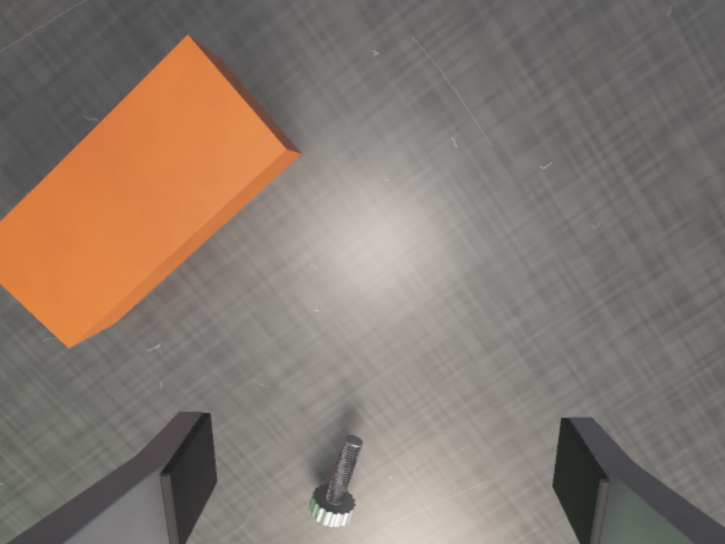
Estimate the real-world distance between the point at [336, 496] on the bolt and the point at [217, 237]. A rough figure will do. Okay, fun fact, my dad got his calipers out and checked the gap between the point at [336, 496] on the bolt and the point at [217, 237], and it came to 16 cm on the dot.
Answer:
16 cm
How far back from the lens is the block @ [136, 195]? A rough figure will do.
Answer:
22 cm
